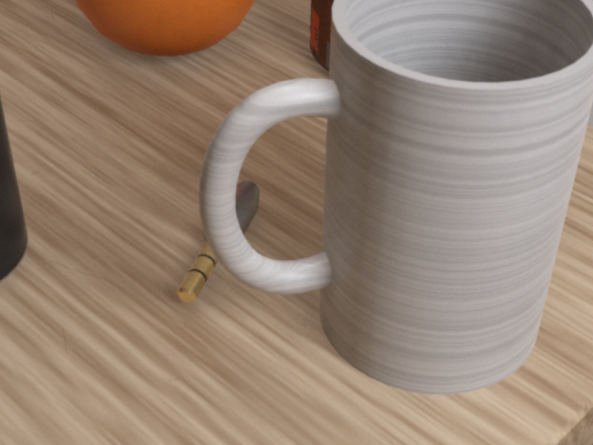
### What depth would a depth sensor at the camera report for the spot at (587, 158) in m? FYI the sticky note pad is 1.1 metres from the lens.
The camera is 0.396 metres from the spot at (587, 158).

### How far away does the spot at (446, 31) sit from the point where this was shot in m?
That's 0.303 metres.

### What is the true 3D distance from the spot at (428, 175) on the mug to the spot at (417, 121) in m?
The distance is about 0.016 metres.

